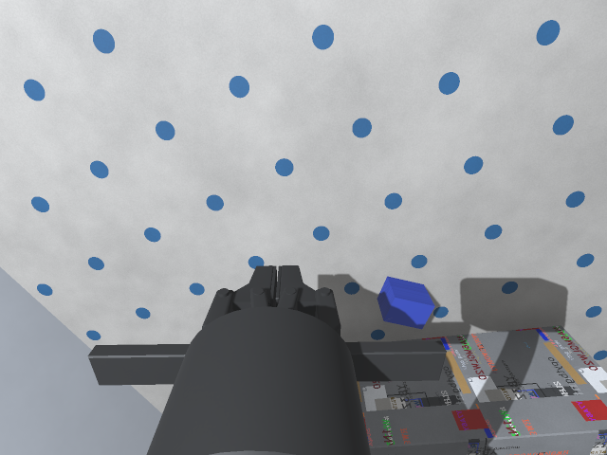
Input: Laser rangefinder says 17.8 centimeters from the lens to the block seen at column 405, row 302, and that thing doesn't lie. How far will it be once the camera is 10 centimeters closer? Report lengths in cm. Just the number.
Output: 7.8
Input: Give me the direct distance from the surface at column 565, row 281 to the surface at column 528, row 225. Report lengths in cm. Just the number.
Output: 4.9
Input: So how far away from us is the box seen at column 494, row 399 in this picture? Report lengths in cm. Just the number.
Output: 17.3
